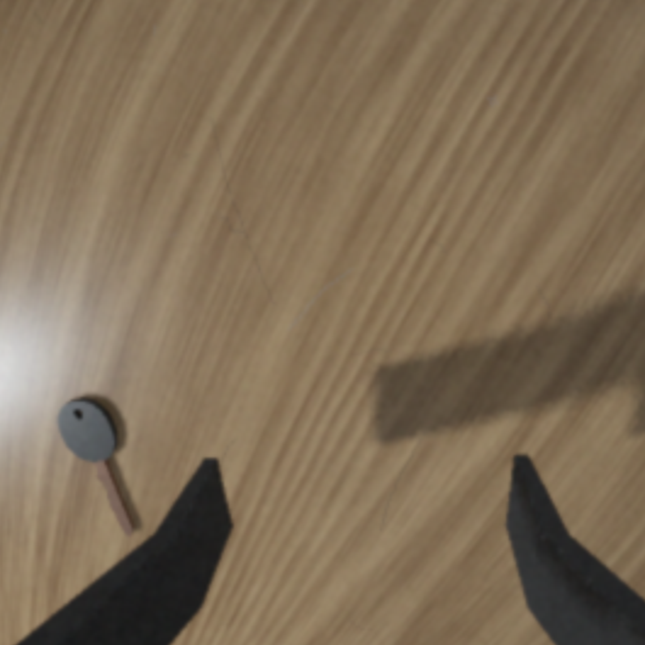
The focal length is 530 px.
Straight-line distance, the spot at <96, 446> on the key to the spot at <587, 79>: 18.3 cm.
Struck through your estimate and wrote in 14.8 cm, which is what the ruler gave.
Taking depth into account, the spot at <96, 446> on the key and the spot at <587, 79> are 14.8 cm apart.
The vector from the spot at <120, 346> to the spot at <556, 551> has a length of 10.6 cm.
